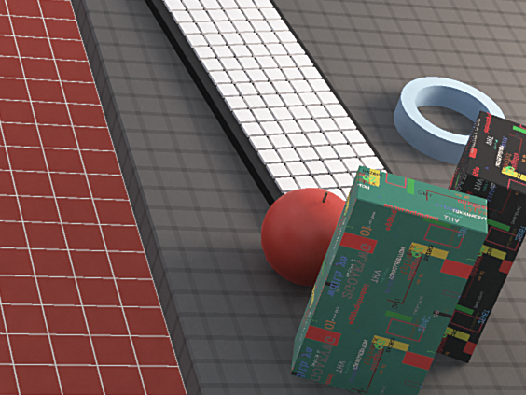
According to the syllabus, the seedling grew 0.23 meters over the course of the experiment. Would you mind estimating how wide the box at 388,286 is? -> roughly 0.1 meters
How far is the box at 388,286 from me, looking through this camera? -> roughly 1.44 meters
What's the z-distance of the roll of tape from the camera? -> roughly 1.85 meters
